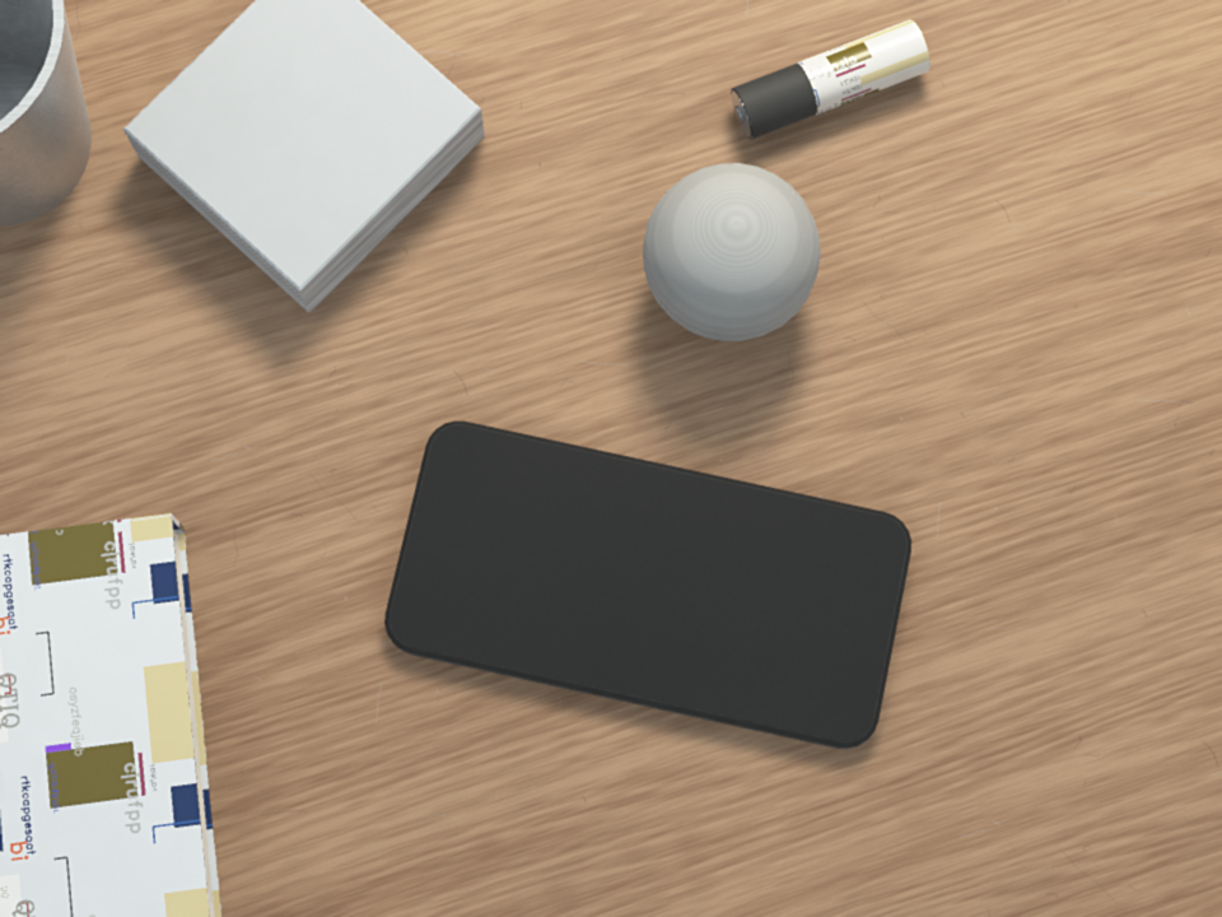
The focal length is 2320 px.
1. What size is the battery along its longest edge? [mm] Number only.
67
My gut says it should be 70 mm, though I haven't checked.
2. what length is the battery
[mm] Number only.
67
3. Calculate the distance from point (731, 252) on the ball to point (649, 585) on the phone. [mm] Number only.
109
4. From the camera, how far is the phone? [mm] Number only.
737
